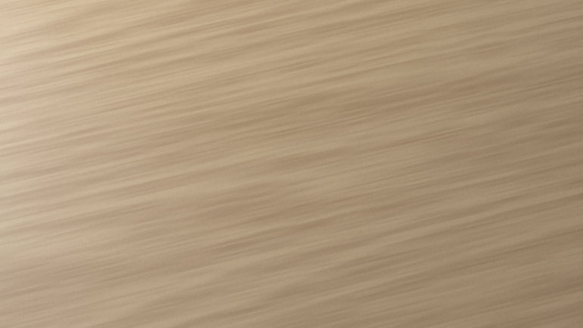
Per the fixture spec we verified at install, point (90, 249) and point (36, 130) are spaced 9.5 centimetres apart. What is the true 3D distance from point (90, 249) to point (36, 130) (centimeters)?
9.5 centimetres

